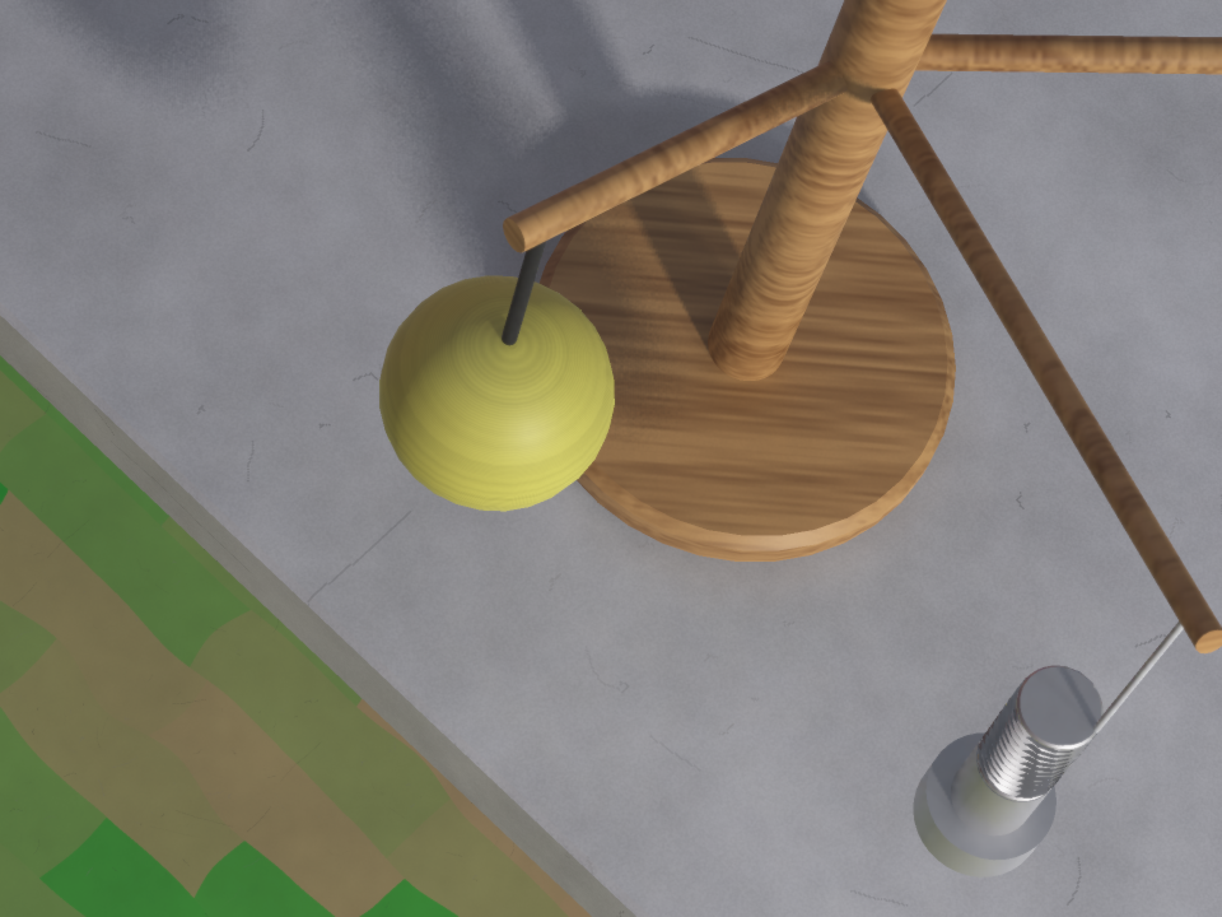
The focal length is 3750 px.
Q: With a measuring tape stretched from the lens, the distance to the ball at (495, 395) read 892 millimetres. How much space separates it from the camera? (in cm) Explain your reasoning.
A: Distance = 89.2 cm, as given
So the depth is 89.2 cm.
